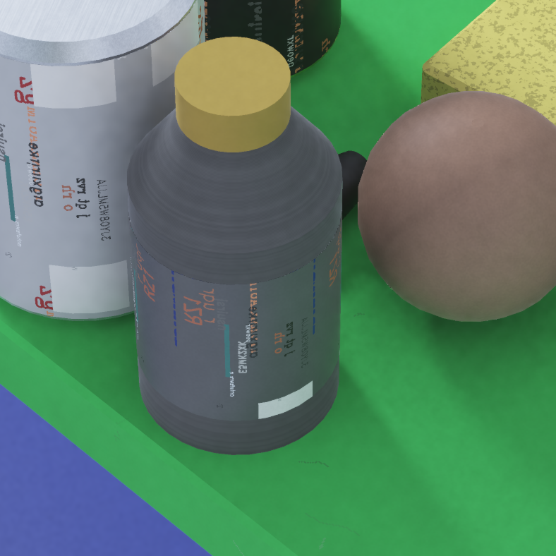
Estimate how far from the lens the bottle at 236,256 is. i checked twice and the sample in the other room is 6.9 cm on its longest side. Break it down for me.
True span ≈ 5.6 cm
Endpoints: (130, 245), (341, 245)
Apparent span = 341 - 130 = 211 px
Focal length ≈ 2830 px
Distance from the camera = focal length · true span / apparent span = 2830 · 5.6 / 211 = 75.1 cm
